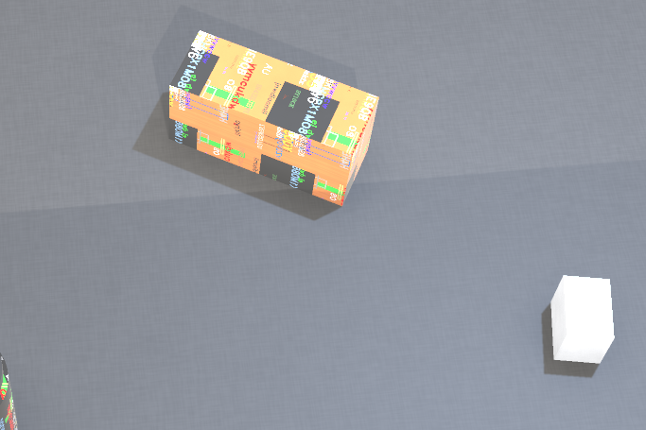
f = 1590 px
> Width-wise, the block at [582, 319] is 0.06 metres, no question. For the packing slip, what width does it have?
0.06 metres.
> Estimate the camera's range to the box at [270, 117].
~1.53 metres.
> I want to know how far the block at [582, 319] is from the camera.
~1.47 metres.
